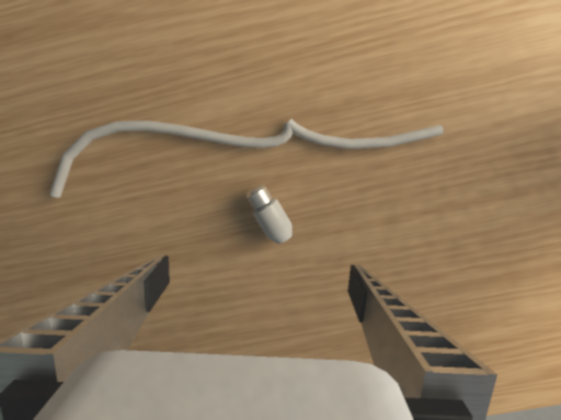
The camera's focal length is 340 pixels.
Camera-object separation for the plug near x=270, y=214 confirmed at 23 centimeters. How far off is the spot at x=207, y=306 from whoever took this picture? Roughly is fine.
about 27 centimeters
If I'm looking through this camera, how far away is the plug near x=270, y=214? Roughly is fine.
23 centimeters
